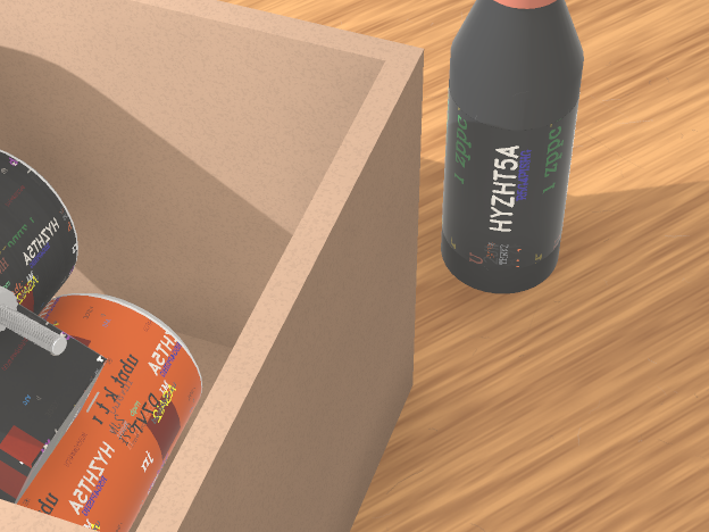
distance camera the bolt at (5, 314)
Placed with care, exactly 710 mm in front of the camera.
710 mm
